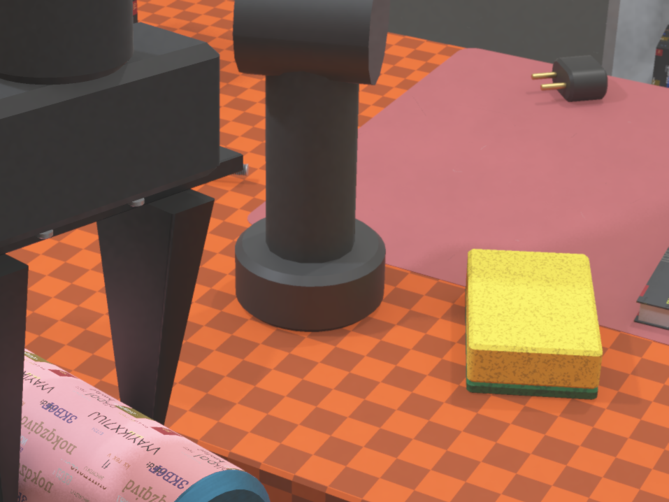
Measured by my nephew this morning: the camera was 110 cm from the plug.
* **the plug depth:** 110 cm
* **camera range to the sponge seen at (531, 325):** 81 cm
